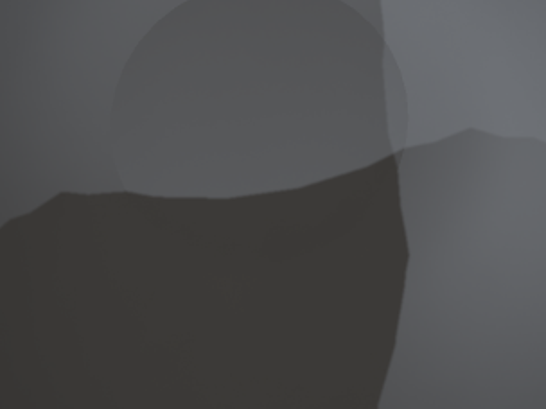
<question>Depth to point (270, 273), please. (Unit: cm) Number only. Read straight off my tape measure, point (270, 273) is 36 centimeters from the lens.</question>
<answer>36</answer>
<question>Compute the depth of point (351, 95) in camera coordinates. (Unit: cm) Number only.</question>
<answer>34.5</answer>
